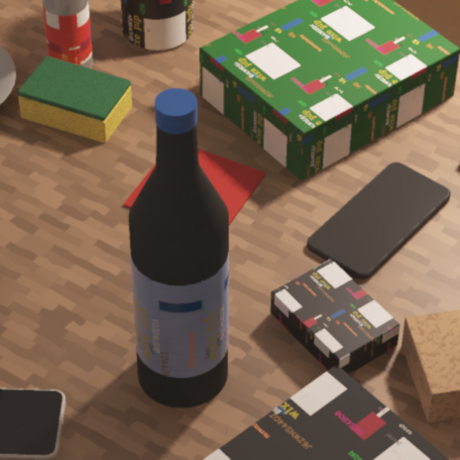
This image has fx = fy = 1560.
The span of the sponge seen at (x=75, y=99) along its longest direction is 0.1m.
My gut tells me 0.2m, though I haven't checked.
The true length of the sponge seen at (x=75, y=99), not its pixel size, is 0.1m.
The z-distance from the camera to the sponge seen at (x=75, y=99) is 1.5m.
